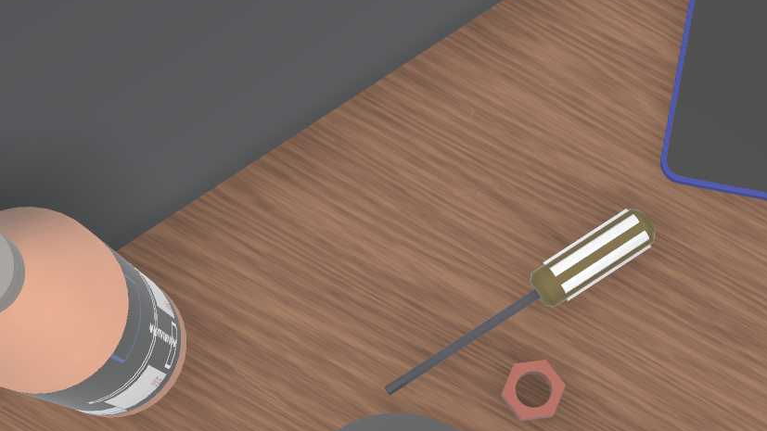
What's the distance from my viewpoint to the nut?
681 millimeters
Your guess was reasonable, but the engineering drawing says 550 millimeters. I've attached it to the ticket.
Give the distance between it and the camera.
550 millimeters
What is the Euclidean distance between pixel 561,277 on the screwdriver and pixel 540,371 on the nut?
36 millimeters
